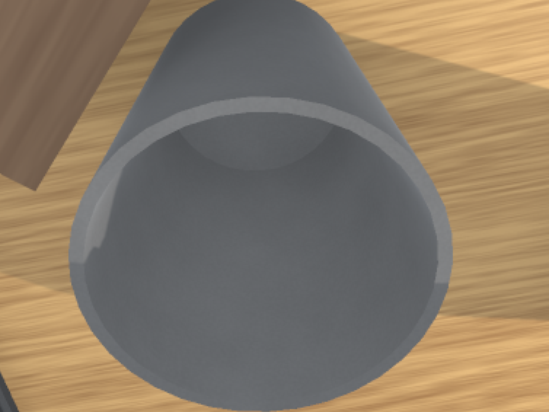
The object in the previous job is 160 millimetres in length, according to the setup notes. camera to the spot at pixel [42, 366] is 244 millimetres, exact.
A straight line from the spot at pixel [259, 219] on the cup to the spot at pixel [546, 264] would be 77 millimetres long.
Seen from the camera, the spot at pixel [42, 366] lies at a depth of 244 millimetres.
